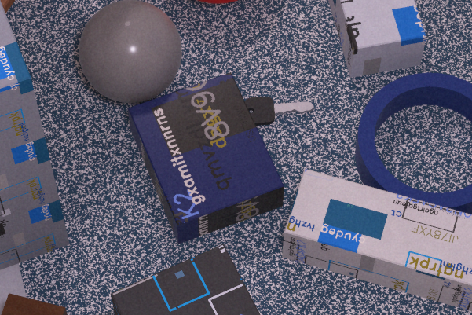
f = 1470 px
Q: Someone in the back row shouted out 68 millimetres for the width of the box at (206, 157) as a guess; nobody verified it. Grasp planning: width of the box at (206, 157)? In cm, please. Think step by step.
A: Distance from the camera ≈ 92.1 cm
Edges: (152, 179), (259, 134)
Size in the image = sqrt((259 - 152)^2 + (179 - 134)^2) = 116 px
True size = distance from the camera * size in the image / focal length = 92.1 * 116 / 1470 = 7.3 cm
